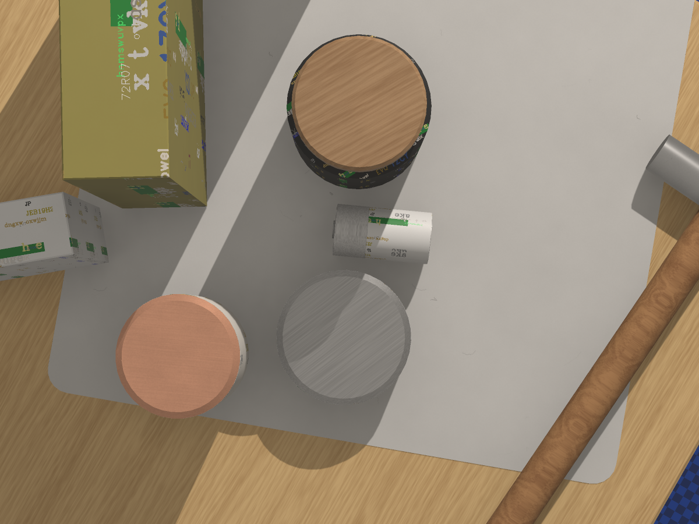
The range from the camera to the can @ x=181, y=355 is 119.2 cm.
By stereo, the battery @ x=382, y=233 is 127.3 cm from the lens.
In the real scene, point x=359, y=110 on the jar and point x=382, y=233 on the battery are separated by 11.5 cm, point to point.
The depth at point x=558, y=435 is 127.9 cm.
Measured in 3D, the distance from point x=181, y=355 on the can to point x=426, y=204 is 20.9 cm.
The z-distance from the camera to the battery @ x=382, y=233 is 127.3 cm.
